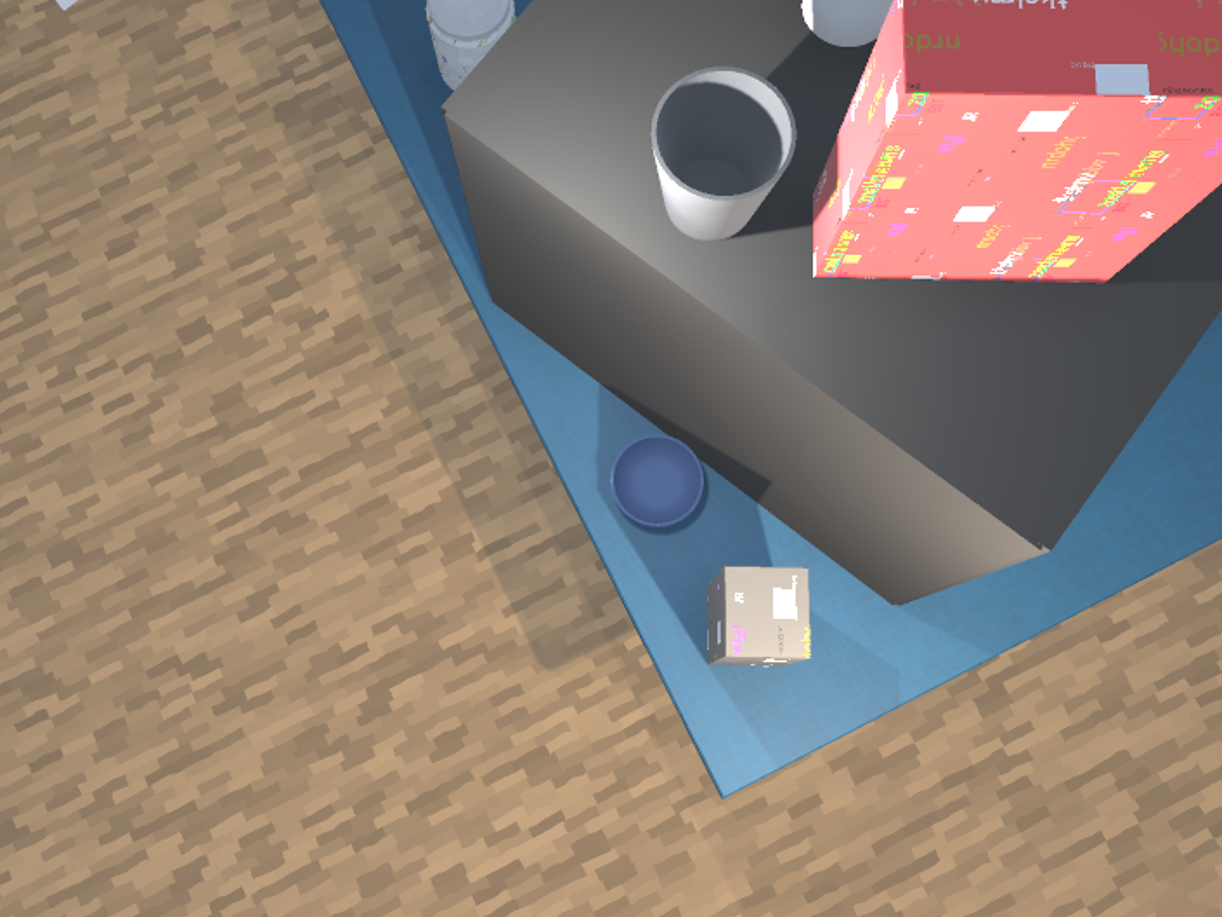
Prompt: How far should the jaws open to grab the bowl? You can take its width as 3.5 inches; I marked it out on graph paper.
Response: 3.5 inches

